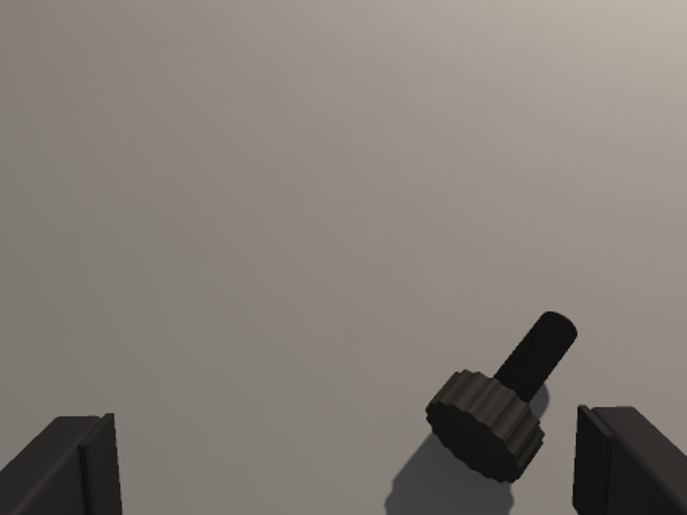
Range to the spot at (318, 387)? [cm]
approximately 24.8 centimeters
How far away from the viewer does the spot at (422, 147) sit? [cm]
approximately 33.1 centimeters
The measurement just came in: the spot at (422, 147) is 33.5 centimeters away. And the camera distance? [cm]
33.5 centimeters
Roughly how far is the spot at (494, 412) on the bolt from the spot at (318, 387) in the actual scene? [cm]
approximately 7.5 centimeters
